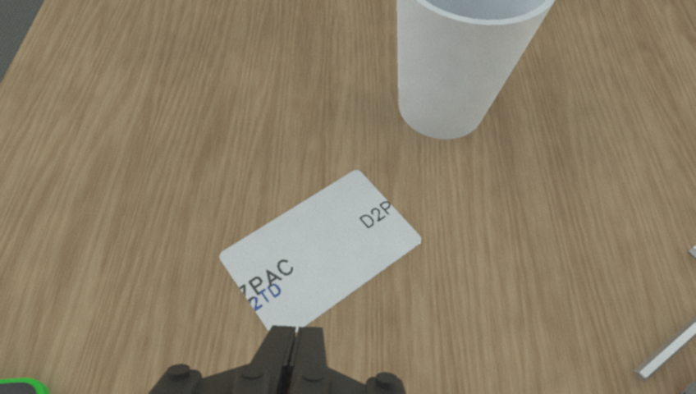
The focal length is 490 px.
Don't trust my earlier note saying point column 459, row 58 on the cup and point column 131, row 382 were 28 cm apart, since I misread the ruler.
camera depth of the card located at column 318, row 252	24 cm
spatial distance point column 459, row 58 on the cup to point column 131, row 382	20 cm
